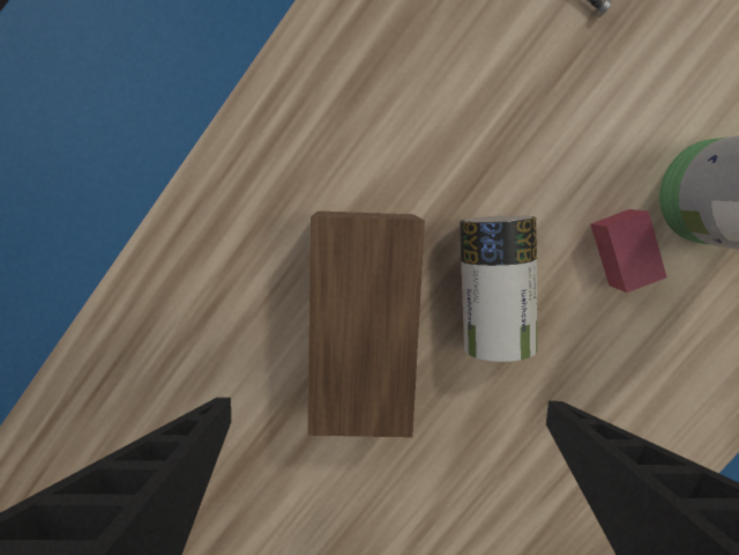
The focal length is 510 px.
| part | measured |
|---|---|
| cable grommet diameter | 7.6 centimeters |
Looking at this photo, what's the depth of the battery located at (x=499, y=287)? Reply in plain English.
Its depth is about 21.6 centimeters.
